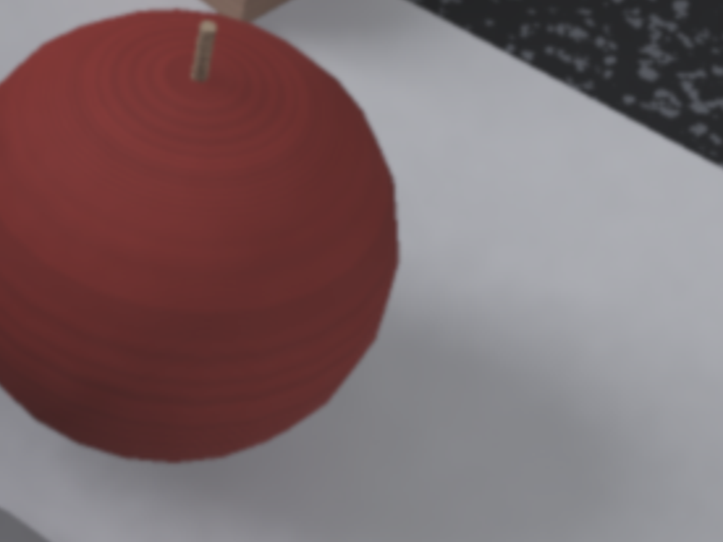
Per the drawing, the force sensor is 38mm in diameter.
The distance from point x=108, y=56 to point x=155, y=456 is 65mm.
